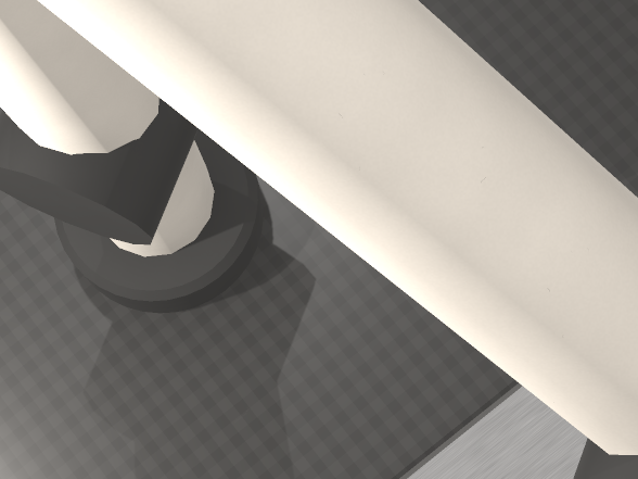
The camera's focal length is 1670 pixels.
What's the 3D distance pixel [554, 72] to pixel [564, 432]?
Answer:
Around 782 mm
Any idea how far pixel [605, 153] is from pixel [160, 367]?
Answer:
Around 230 mm
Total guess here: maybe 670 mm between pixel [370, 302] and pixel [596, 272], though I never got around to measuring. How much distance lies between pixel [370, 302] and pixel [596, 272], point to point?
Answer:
Around 384 mm
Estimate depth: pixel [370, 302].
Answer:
Around 774 mm
